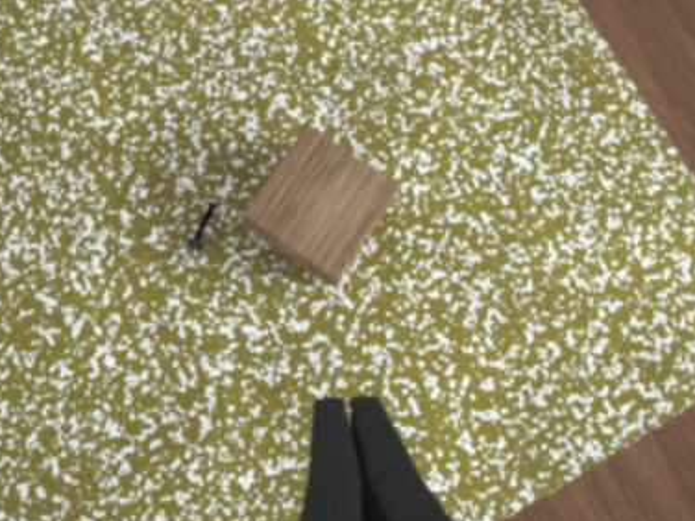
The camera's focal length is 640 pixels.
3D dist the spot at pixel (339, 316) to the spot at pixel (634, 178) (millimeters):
166
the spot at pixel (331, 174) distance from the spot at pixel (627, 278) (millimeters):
162
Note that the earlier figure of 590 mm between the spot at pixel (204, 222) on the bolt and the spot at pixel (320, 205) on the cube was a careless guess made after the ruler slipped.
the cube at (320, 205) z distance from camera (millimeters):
268
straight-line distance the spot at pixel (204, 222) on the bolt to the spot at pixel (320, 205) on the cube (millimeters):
68
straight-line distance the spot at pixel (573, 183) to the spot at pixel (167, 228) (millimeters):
204
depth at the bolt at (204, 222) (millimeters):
304
